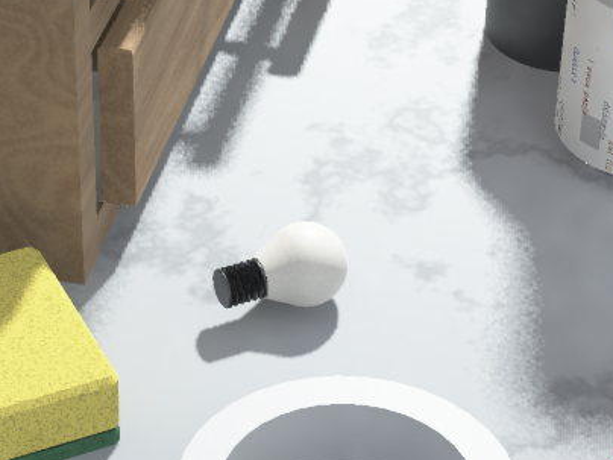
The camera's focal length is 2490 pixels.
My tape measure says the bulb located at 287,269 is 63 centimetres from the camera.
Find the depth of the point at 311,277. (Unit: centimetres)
The depth is 63 centimetres.
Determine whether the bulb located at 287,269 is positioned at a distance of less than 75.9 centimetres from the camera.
Yes
